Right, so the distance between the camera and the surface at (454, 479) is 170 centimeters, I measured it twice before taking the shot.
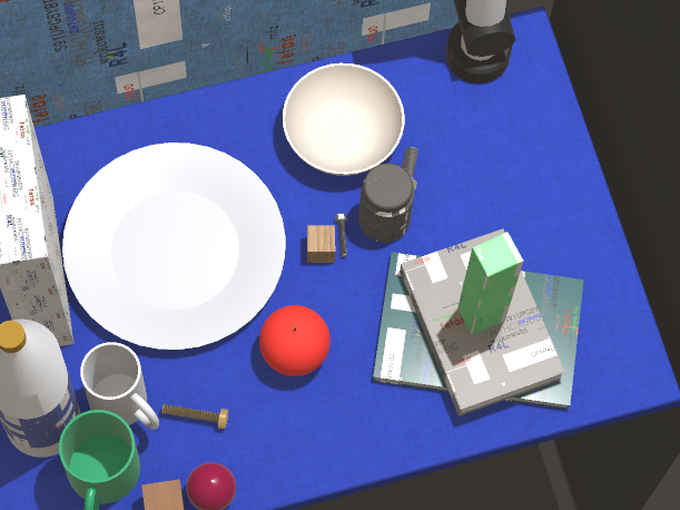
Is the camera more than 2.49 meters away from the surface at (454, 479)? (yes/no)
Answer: No
